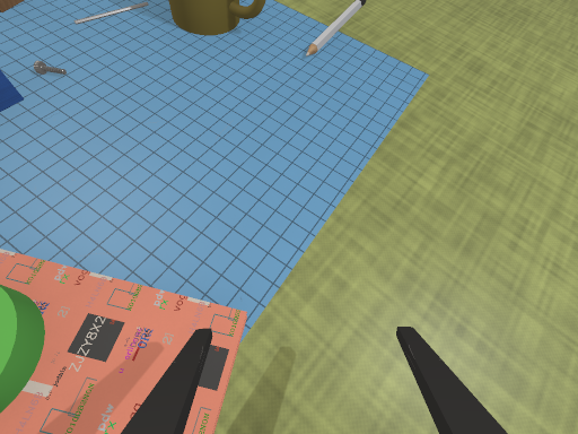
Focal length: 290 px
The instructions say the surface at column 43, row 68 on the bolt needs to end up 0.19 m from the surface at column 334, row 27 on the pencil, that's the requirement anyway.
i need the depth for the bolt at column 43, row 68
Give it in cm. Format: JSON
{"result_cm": 23.2}

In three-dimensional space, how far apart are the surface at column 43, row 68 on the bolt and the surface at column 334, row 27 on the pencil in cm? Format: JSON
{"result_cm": 26.2}

